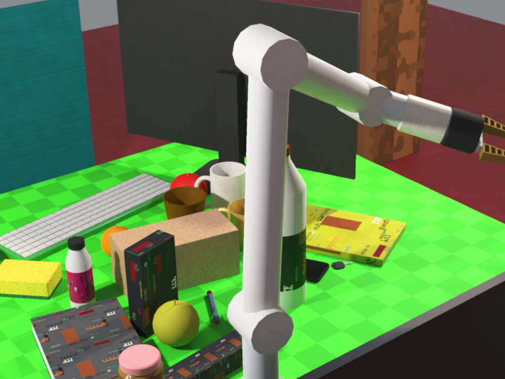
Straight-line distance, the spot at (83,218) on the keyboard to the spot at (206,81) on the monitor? Roughly 0.42 m
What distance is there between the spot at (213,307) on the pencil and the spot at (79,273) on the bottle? Roughly 0.25 m
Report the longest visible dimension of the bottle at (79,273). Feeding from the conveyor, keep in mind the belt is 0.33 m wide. Roughly 0.13 m
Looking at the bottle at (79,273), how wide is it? Roughly 0.04 m
